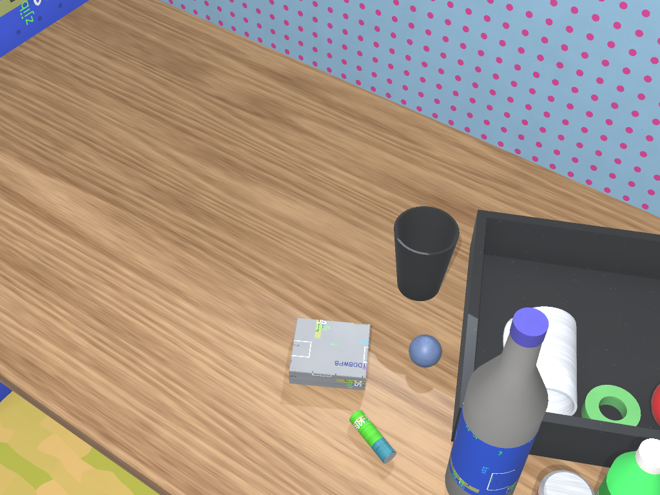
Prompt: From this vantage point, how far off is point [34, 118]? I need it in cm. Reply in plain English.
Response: Roughly 134.3 centimeters.

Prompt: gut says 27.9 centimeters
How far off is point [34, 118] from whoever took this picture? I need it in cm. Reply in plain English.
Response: Roughly 134.3 centimeters.

